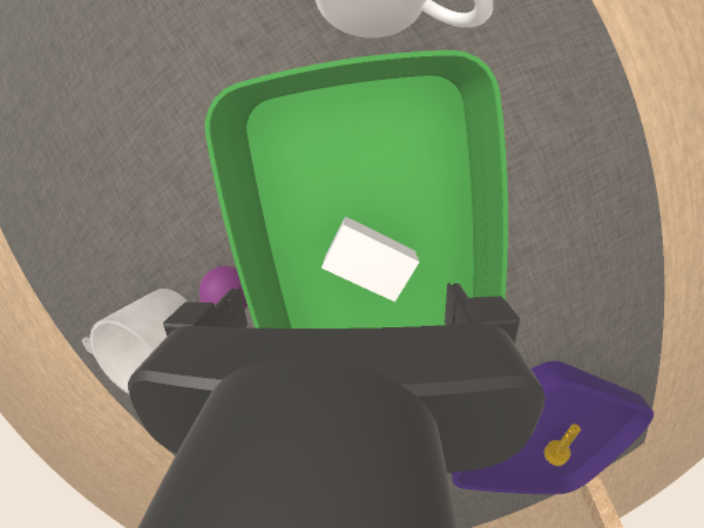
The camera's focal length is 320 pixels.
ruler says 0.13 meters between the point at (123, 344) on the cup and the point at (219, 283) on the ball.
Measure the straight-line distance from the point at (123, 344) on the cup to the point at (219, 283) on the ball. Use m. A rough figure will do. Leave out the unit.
0.13
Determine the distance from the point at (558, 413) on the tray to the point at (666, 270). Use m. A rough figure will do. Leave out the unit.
1.2
